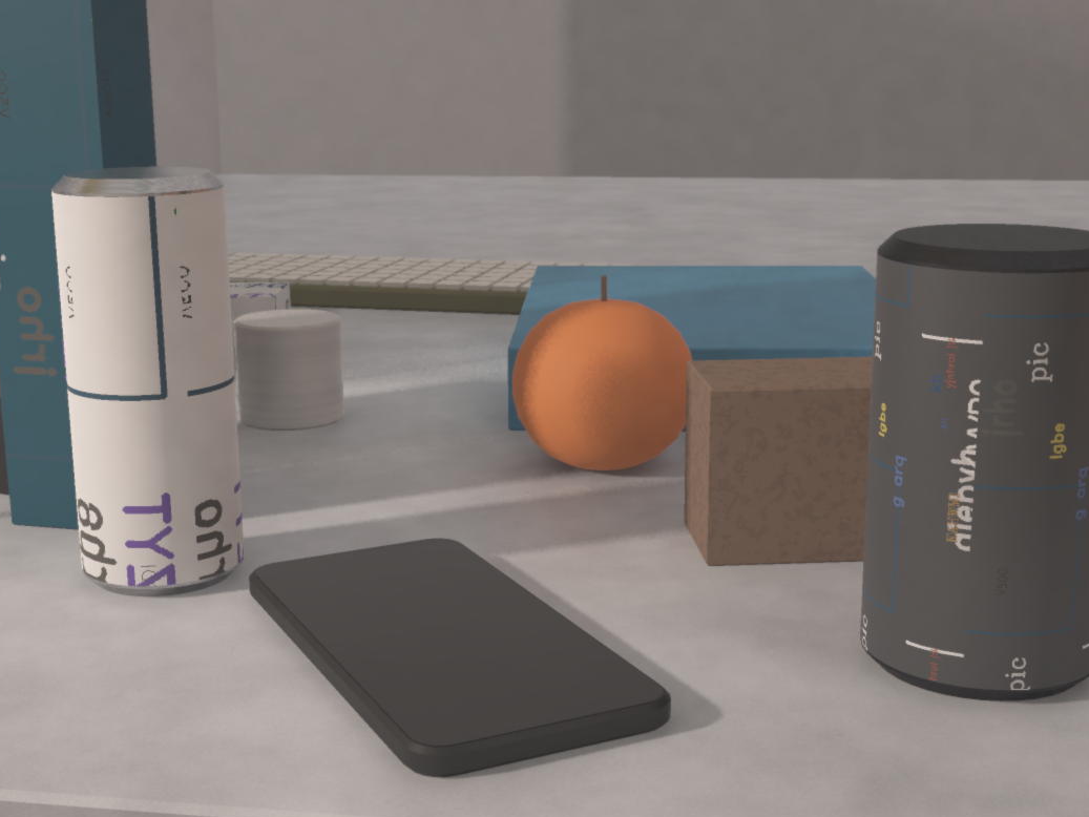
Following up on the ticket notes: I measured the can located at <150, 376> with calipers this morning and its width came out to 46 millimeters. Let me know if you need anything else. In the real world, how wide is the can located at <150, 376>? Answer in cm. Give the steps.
True span ≈ 4.6 cm (from the question)
So the width is 4.6 cm.
